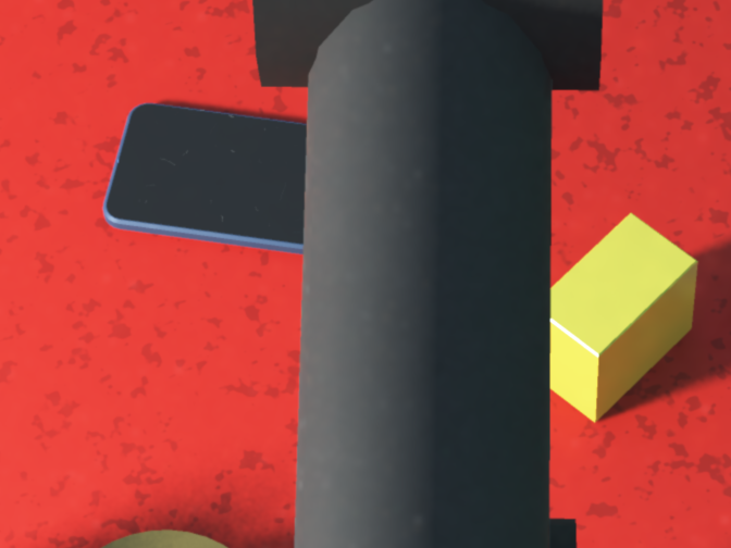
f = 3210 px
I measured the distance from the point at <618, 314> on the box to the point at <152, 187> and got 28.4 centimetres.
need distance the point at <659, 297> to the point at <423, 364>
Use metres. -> I get 0.646 metres.
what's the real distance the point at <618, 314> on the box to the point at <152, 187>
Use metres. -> I get 0.284 metres.
